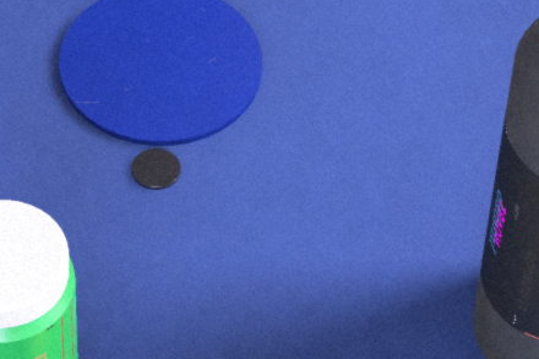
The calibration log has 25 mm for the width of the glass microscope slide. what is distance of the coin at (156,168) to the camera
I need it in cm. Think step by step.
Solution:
Actual span ≈ 2.4 cm
Edges: (131, 169), (180, 169)
Apparent span = 180 - 131 = 49 px
Focal length ≈ 2810 px
Depth = focal length * actual span / apparent span = 2810 * 2.4 / 49 = 137.6 cm
